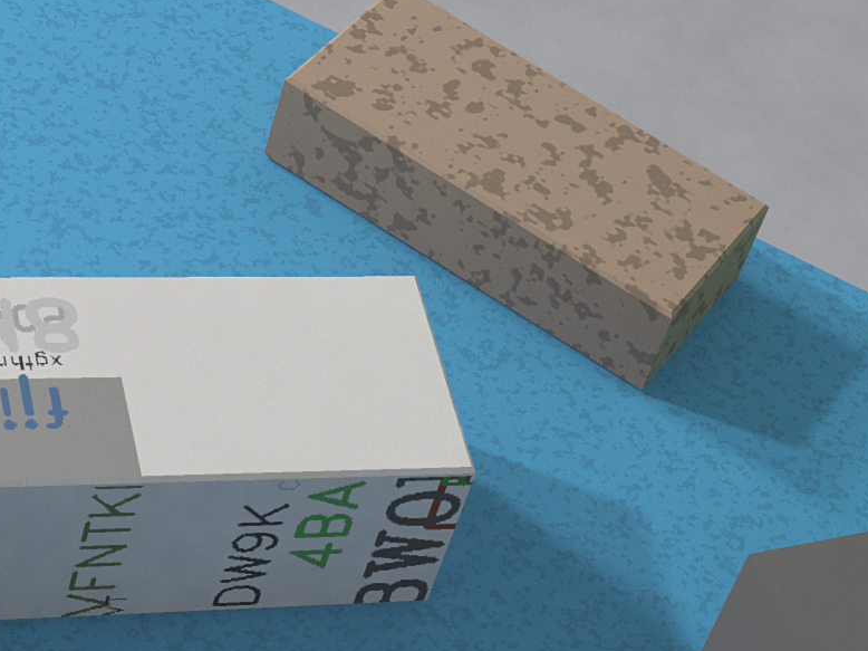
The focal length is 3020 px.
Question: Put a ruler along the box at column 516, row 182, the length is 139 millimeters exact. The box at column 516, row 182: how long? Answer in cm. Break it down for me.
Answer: Physical span ≈ 13.9 cm (from the question)
There's nothing to calculate: the length is 13.9 cm.
